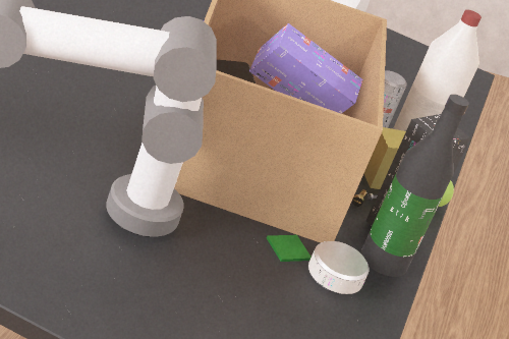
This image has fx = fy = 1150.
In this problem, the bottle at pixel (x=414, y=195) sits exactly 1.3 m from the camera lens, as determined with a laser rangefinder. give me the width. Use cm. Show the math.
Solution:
Distance ≈ 130.0 cm (given)
Opposite edges: (396, 173), (441, 195)
Apparent span = √((441 − 396)² + (195 − 173)²) = 50 px
Real span = distance × apparent span / focal length = 130.0 × 50 / 1150 = 5.7 cm
